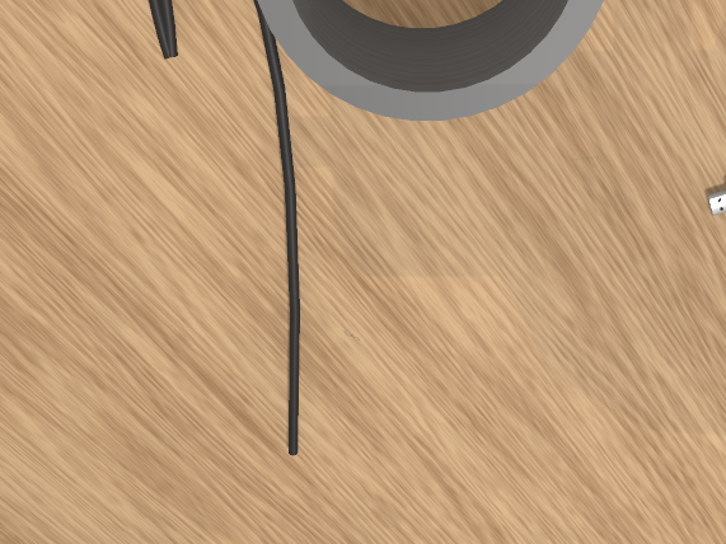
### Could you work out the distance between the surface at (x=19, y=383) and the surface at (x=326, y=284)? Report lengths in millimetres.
approx 129 millimeters

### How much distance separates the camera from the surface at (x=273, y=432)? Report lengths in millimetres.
The depth is 430 millimeters.

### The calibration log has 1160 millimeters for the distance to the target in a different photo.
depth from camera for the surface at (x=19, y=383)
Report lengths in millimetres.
It's about 418 millimeters away.

